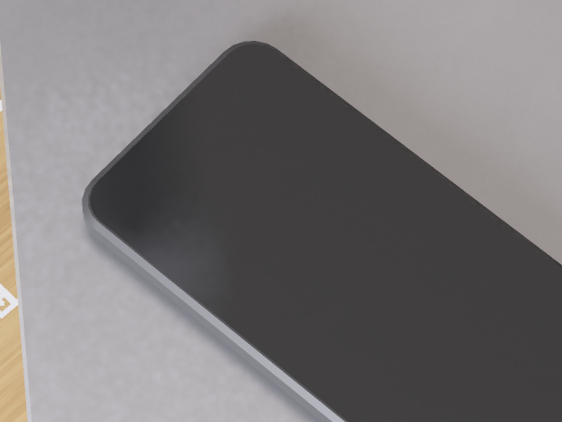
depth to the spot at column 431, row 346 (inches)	24.5
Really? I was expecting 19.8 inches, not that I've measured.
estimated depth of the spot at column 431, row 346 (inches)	24.5
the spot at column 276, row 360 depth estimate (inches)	24.4
